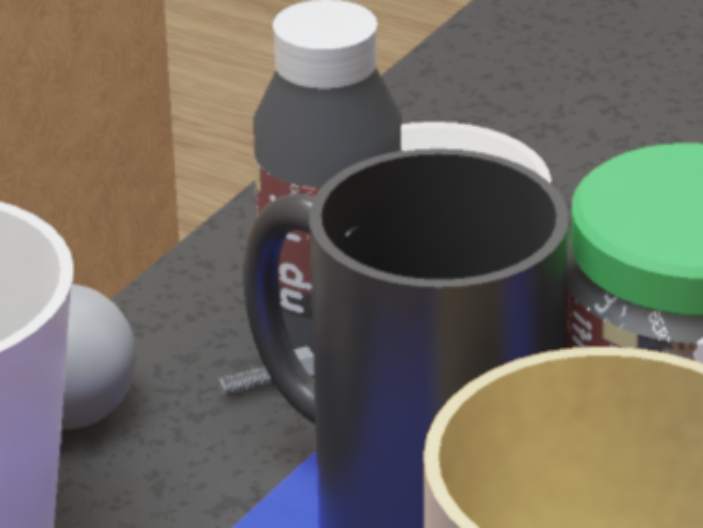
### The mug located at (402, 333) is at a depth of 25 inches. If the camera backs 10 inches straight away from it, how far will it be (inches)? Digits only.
35

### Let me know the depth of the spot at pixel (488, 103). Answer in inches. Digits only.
36.4

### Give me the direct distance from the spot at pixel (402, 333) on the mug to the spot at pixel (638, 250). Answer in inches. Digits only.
2.6

